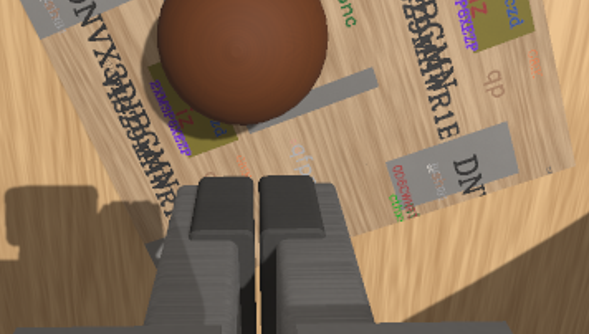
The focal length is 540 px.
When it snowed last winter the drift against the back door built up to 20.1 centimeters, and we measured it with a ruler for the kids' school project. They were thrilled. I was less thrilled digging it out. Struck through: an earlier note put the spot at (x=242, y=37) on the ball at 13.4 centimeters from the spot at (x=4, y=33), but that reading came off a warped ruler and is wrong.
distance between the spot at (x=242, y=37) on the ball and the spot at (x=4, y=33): 14.4 centimeters
